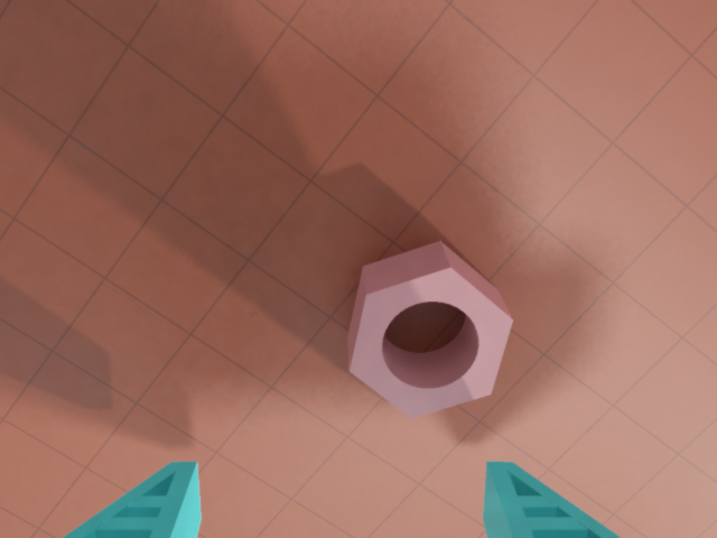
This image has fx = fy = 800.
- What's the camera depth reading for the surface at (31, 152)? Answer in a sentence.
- The camera is separated from the surface at (31, 152) by 5.4 inches.
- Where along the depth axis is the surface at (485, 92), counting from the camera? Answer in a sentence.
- In camera coordinates, the surface at (485, 92) has a depth of 5.4 inches.
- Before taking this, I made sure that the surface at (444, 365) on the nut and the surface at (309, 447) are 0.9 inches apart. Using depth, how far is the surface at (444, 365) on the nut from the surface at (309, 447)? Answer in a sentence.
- Going straight from the surface at (444, 365) on the nut to the surface at (309, 447) covers 0.9 inches.
